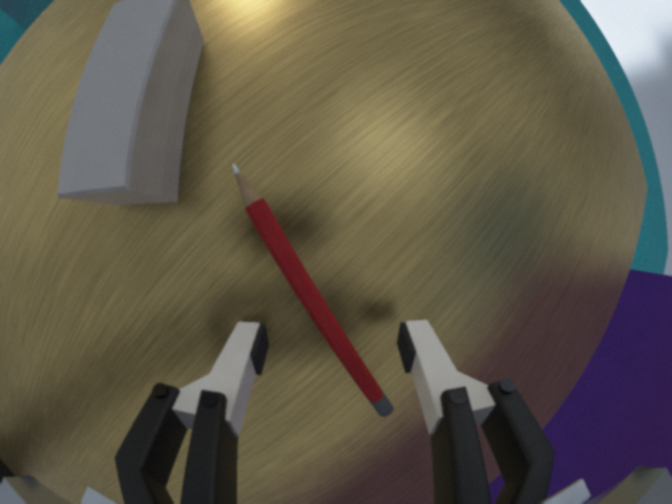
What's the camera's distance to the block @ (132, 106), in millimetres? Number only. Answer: 44
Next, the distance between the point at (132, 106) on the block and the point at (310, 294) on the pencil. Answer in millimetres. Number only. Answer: 76
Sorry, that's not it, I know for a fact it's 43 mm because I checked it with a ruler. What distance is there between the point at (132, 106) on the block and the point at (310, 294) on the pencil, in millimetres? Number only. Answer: 43
